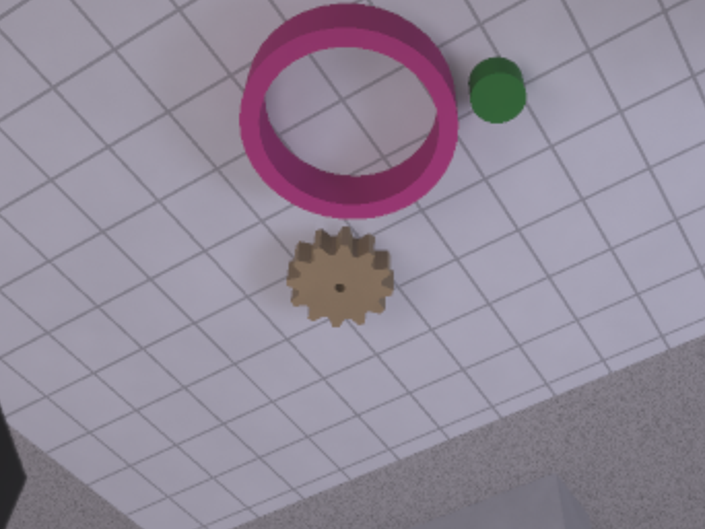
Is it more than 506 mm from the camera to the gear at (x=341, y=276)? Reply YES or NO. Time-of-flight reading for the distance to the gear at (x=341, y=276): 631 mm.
YES

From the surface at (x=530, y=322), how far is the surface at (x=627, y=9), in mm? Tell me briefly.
Straight line: 235 mm.

